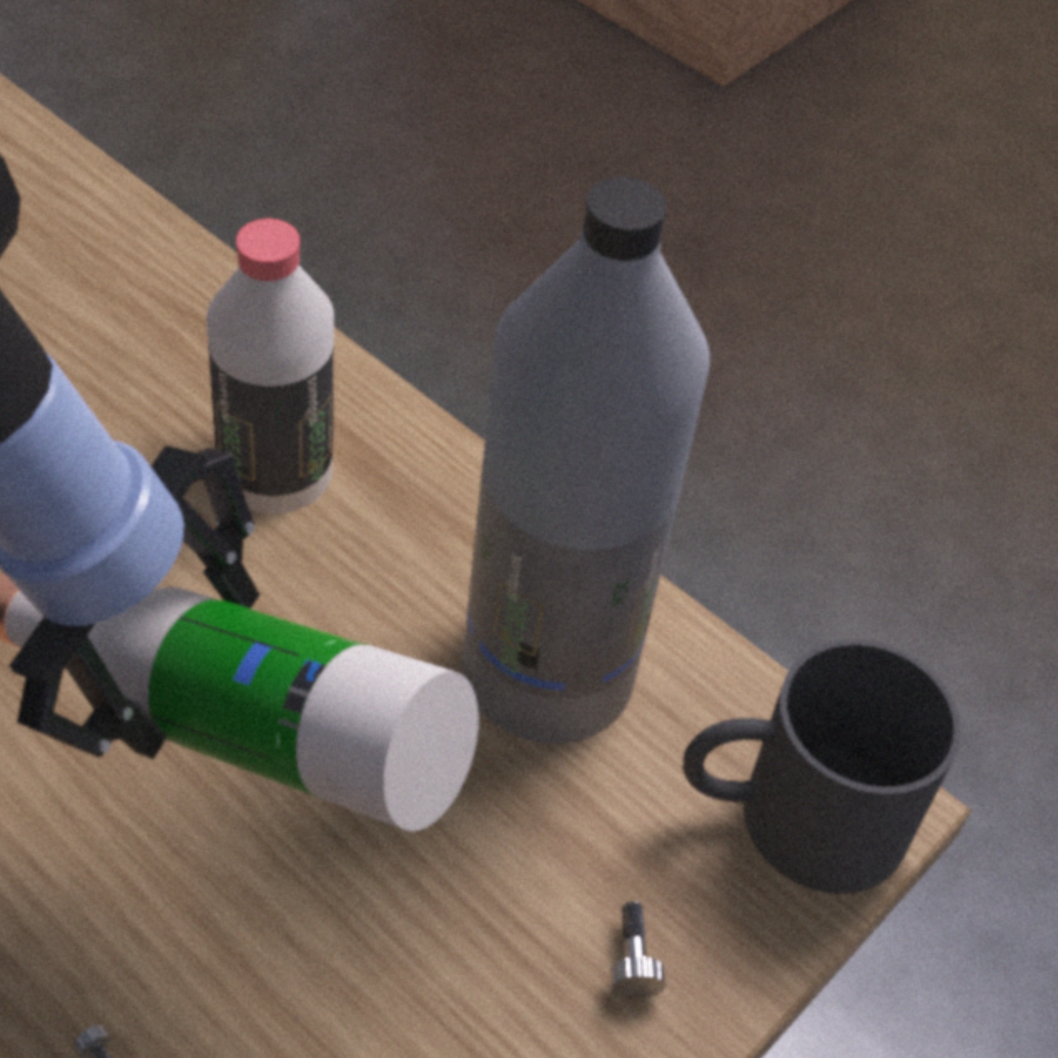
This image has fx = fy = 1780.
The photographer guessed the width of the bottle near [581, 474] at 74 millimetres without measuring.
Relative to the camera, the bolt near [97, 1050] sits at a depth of 749 millimetres.
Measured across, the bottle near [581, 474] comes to 83 millimetres.
